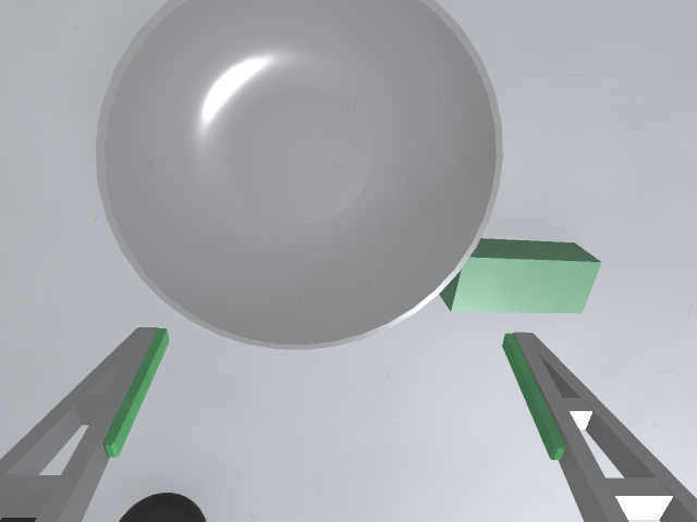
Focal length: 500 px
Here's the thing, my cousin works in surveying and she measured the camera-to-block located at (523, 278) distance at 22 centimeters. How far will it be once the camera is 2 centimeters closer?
20 centimeters
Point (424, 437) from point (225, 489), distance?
About 11.3 centimeters
